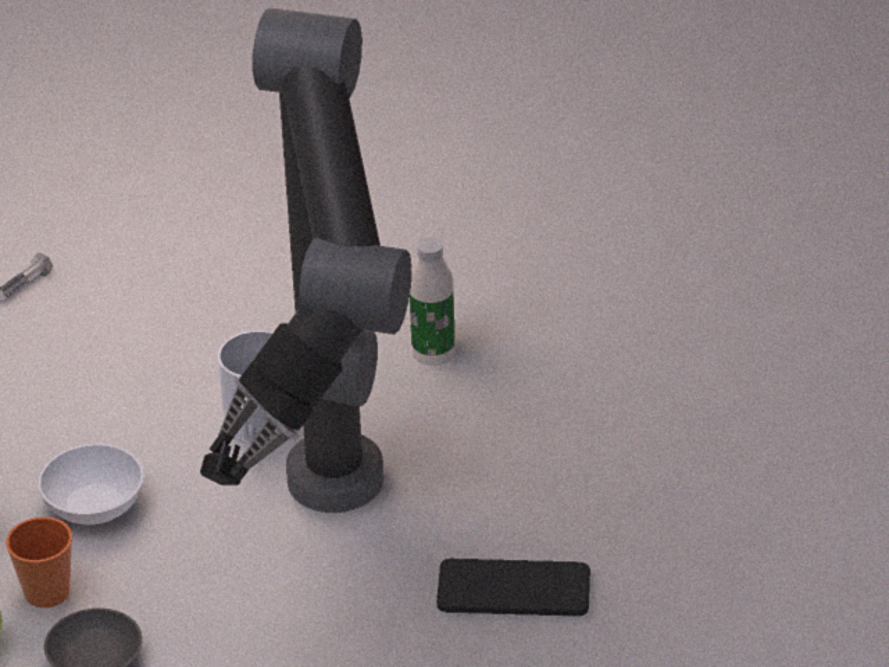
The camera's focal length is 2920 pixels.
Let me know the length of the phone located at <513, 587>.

Approximately 16 cm

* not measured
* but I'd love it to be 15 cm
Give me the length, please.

Approximately 16 cm

